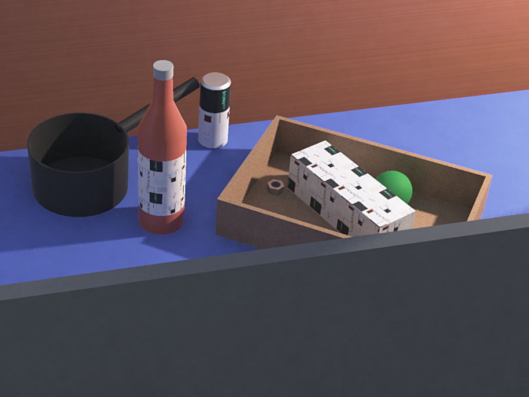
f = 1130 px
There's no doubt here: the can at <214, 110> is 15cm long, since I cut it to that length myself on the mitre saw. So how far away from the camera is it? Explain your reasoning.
Physical size ~ 15.0 cm (given)
Endpoints: (211, 149), (216, 72)
Apparent size = sqrt((216 - 211)**2 + (149 - 72)**2) = 77 px
Depth = focal length * physical size / apparent size = 1130 * 15.0 / 77 = 220.1 cm
